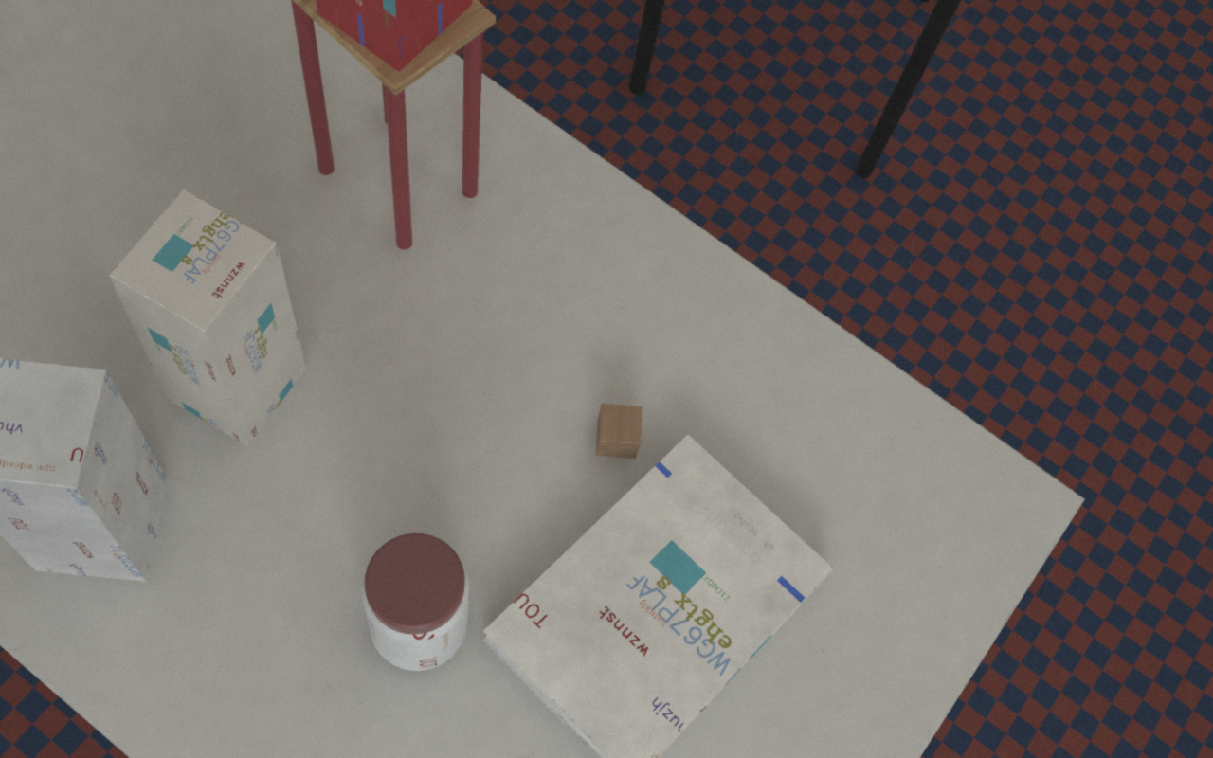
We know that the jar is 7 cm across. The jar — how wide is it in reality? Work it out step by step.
Real size = 7.0 cm (given)
No estimate is needed, so the answer is 7.0 cm.
